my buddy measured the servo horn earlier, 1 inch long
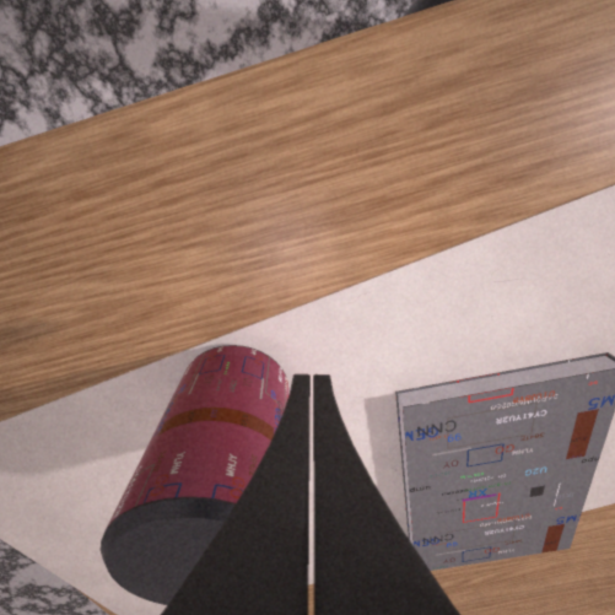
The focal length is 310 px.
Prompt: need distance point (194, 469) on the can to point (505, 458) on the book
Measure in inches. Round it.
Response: 10

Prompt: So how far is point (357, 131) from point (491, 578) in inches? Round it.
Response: 20

